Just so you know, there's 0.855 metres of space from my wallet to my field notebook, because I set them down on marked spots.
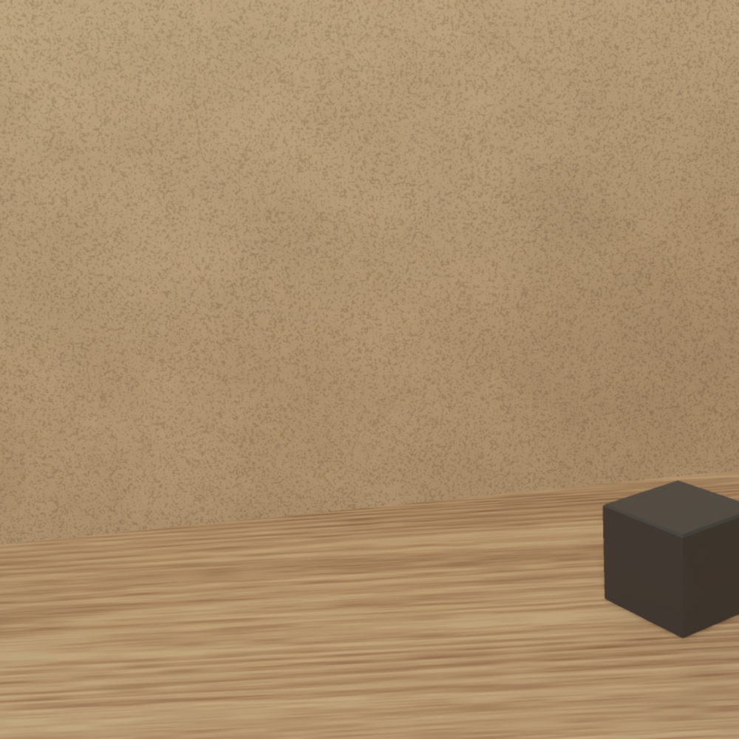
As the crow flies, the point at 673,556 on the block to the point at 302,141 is 0.203 metres.
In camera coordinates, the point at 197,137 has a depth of 0.393 metres.
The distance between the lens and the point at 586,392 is 0.43 metres.
